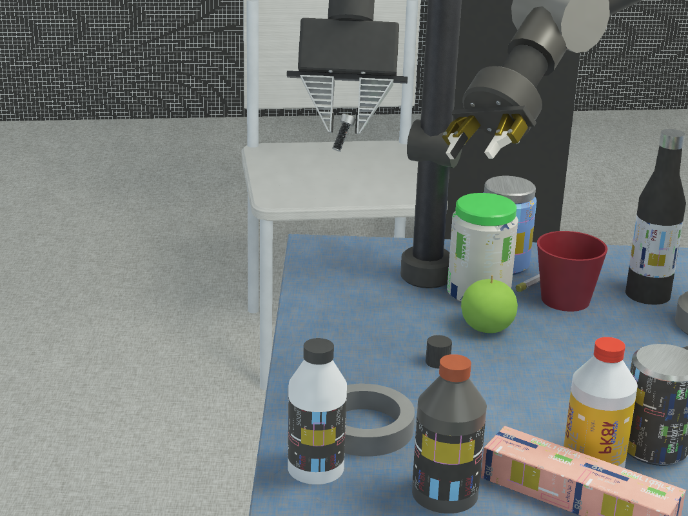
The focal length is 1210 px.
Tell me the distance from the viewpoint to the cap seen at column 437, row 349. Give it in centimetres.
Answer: Along the camera's viewing axis, the cap seen at column 437, row 349 is 143.4cm out.
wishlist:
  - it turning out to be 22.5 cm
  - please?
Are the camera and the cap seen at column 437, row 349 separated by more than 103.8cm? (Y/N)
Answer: Y
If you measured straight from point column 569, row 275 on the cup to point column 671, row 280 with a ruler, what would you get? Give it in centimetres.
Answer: The vector from point column 569, row 275 on the cup to point column 671, row 280 has a length of 15.6cm.
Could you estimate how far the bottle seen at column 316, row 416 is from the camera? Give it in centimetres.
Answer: Measured from the camera, the bottle seen at column 316, row 416 is 119.5cm away.
